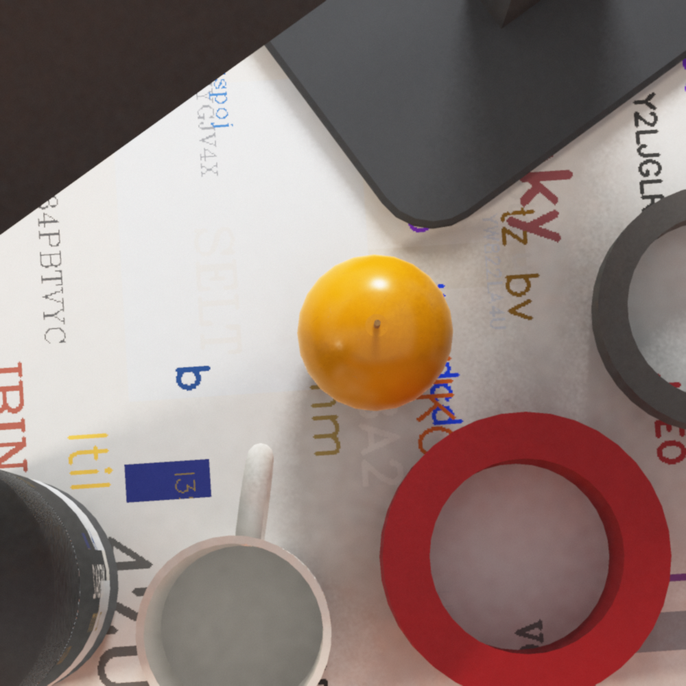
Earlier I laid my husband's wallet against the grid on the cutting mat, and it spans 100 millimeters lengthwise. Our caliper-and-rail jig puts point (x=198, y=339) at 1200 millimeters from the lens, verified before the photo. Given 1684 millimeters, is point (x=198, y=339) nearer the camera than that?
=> Yep
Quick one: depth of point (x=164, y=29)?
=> 892 millimeters from the camera.
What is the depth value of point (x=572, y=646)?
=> Depth: 1128 millimeters.
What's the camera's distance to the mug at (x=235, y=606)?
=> 1182 millimeters.
